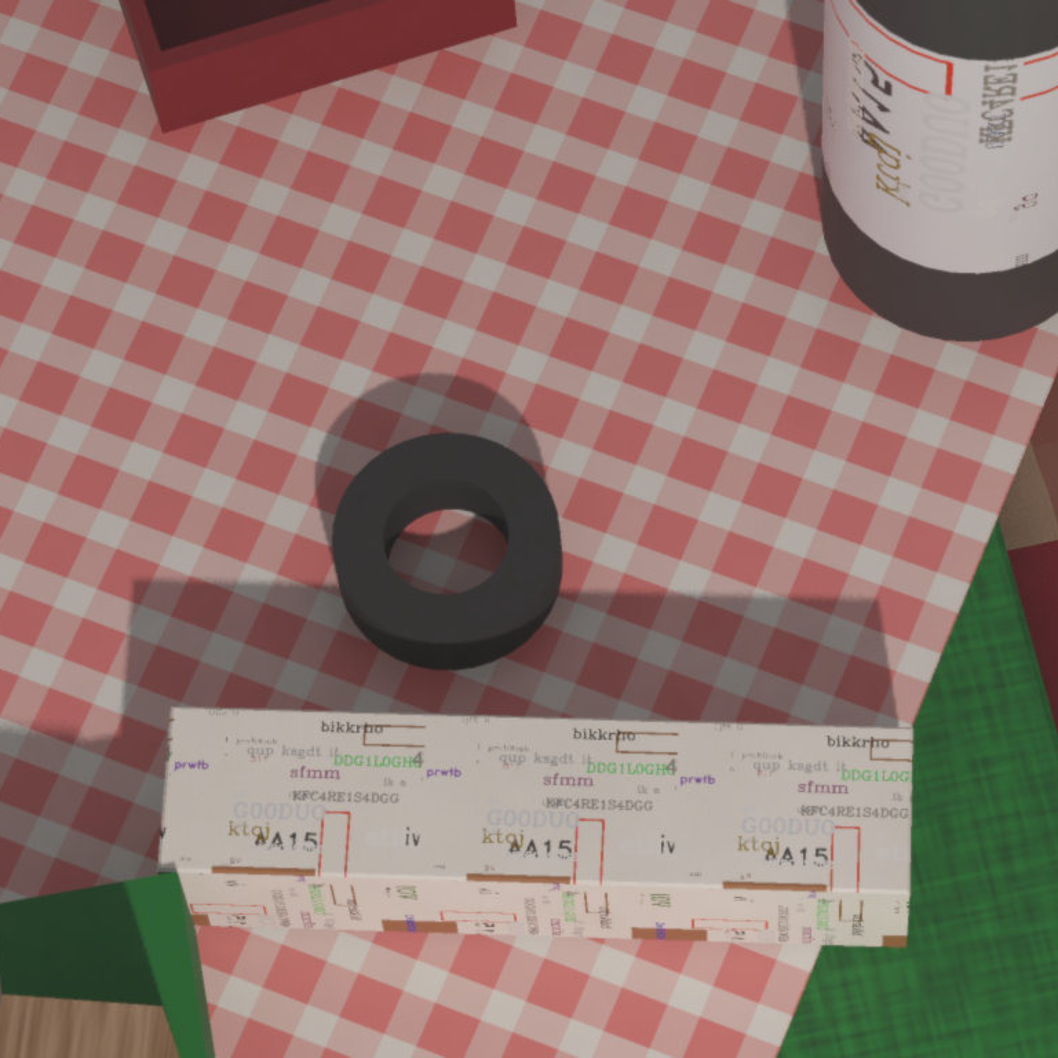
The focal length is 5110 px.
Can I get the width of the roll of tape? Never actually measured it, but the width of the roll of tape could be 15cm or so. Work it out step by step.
Distance ≈ 129.6 cm
Edge pixels: (336, 567), (560, 535)
Apparent span = √((560 − 336)² + (567 − 535)²) = 226 px
Actual span = distance × apparent span / focal length = 129.6 × 226 / 5110 = 5.7 cm
